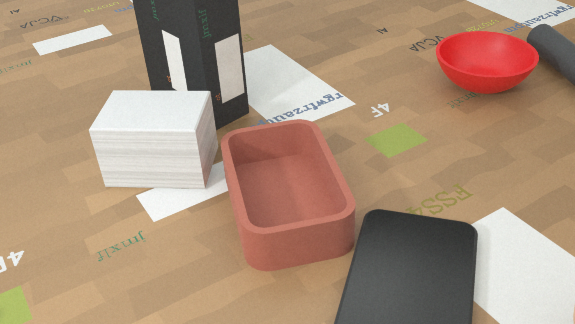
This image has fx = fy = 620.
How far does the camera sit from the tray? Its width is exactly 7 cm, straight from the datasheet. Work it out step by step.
Real size = 7.0 cm, as given
Opposite edges: (231, 205), (345, 181)
Size in the image = sqrt((345 - 231)**2 + (205 - 181)**2) = 116 px
Depth = focal length * real size / size in the image = 620 * 7.0 / 116 = 37.4 cm
